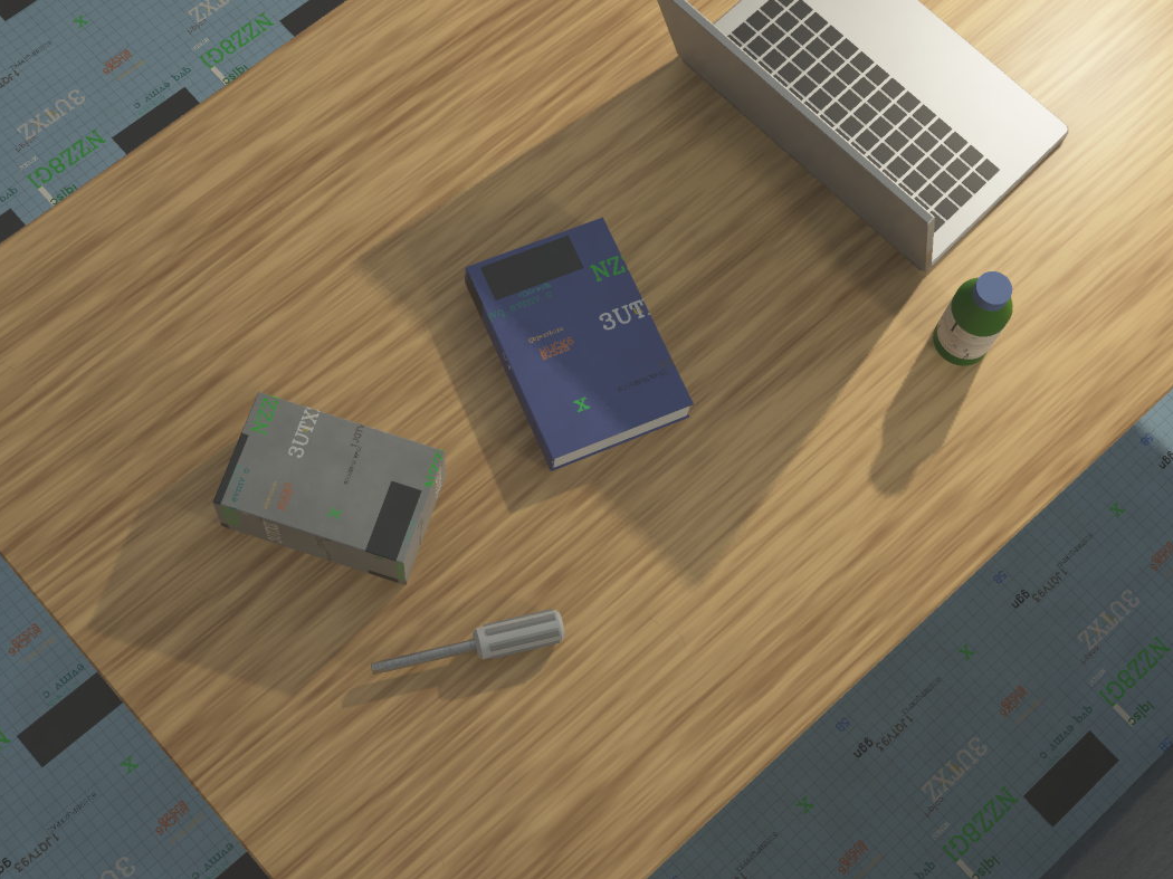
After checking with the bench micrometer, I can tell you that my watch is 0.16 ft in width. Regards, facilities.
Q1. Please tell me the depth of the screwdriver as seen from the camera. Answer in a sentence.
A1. The screwdriver is at a depth of 5 ft.

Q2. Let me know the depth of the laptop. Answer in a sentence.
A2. The distance between the lens and the laptop is 5 ft.

